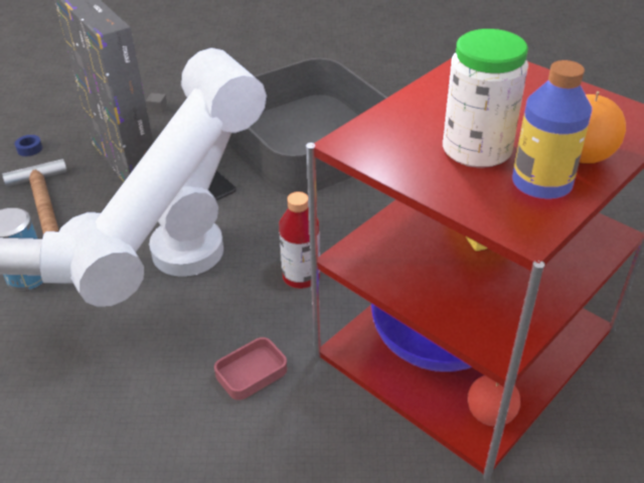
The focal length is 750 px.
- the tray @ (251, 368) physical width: 4 inches.
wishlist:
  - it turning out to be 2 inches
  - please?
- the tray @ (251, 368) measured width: 4 inches.
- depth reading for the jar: 29 inches.
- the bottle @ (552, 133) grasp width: 2 inches.
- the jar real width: 3 inches.
